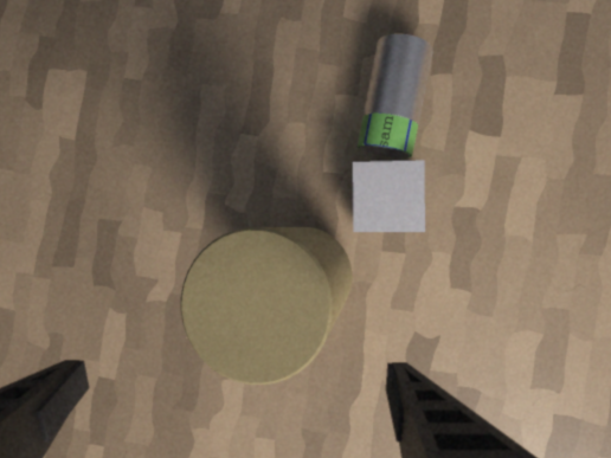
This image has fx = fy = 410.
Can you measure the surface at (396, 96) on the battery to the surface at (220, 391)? 17 cm
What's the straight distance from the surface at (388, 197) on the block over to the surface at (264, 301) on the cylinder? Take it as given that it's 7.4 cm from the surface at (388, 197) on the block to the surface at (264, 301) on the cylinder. 7.4 cm
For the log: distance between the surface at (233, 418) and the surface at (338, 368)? 6.1 cm
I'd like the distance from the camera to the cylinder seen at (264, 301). 12.9 cm
